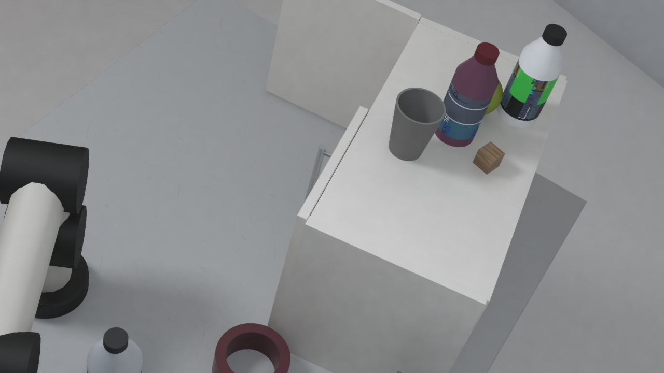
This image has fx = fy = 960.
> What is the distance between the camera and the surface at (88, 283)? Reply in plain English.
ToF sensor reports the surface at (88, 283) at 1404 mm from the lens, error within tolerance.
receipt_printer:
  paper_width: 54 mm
The distance between the lens and the surface at (88, 283) is 1404 mm.
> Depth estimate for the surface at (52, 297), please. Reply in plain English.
The distance between the lens and the surface at (52, 297) is 1354 mm.
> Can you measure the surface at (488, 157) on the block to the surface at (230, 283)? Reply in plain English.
The direct distance between the surface at (488, 157) on the block and the surface at (230, 283) works out to 447 mm.
